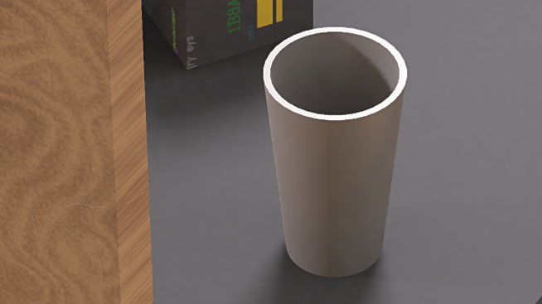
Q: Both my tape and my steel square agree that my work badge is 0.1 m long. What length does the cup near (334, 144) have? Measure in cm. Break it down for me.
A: Distance ~ 176.1 cm
Edge pixels: (328, 27), (361, 271)
Size in the image = sqrt((361 - 328)**2 + (271 - 27)**2) = 246 px
Focal length ~ 3780 px
True size = distance * size in the image / focal length = 176.1 * 246 / 3780 = 11.5 cm
